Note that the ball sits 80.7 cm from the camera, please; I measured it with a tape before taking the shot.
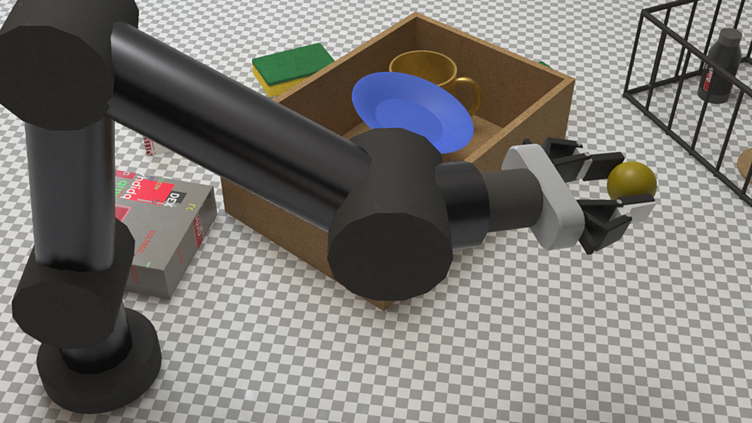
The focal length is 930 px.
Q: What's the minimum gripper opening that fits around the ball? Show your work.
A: Depth ≈ 80.7 cm, as given
Edge pixels: (607, 181), (656, 178)
Span in the image = √((656 - 607)² + (181 - 178)²) = 49 px
Real span = depth · span in the image / focal length = 80.7 · 49 / 930 = 4.3 cm
